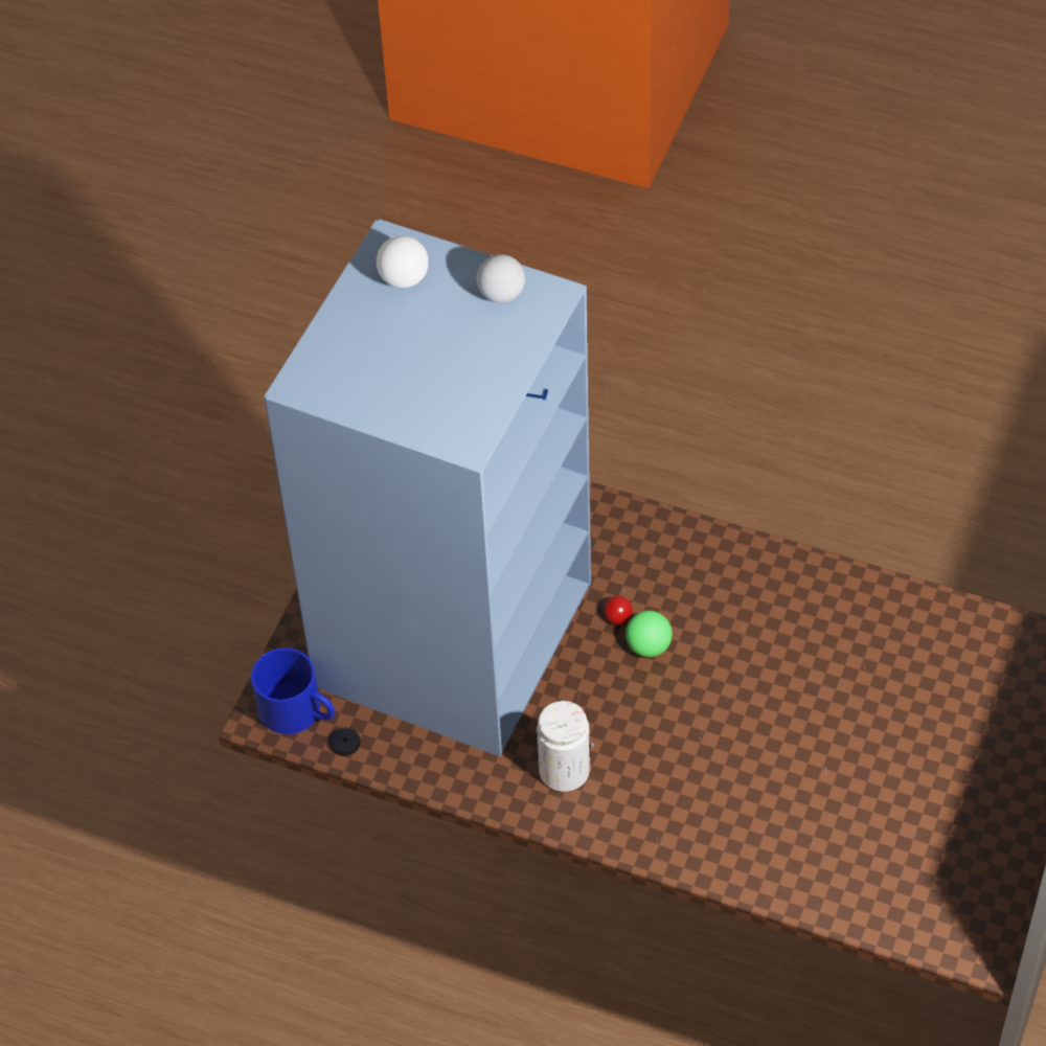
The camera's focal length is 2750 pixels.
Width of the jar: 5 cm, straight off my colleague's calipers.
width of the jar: 5 cm
